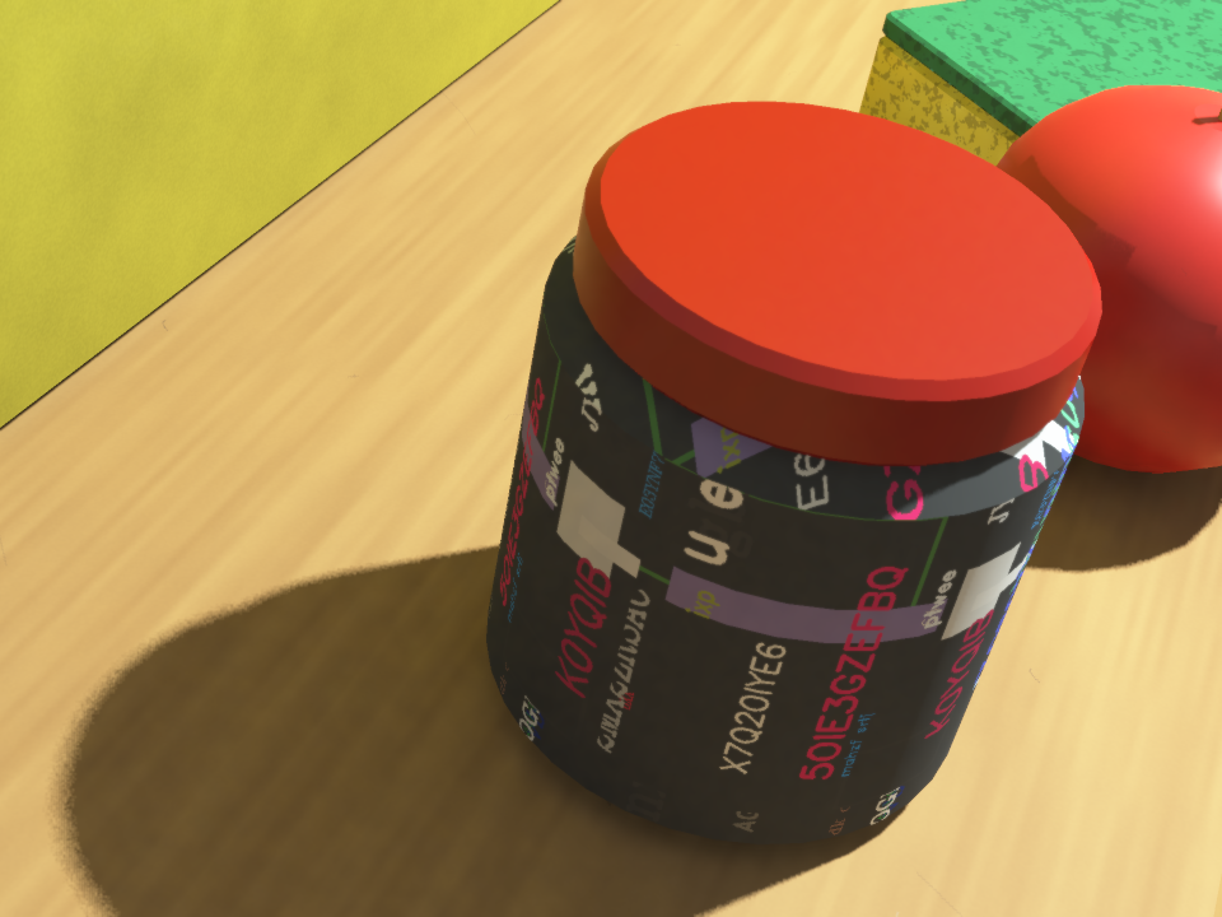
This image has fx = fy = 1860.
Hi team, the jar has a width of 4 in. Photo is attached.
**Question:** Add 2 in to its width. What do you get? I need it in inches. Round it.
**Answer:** 6 in

